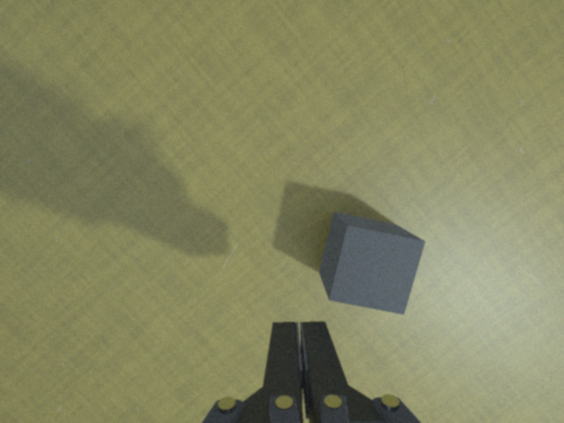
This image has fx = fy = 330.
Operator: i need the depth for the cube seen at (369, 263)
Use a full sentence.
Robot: The depth of the cube seen at (369, 263) is 6.2 inches.
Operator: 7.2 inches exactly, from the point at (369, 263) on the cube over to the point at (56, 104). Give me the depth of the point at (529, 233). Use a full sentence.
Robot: The distance from the camera to the point at (529, 233) is 7.6 inches.
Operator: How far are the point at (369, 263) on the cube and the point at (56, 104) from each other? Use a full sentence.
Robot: From the point at (369, 263) on the cube to the point at (56, 104) it is 7.2 inches.
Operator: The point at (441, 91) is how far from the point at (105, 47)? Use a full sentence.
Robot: The segment joining the point at (105, 47) and the point at (441, 91) has a length of 7.1 inches.
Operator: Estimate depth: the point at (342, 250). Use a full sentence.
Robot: The camera is separated from the point at (342, 250) by 6.1 inches.
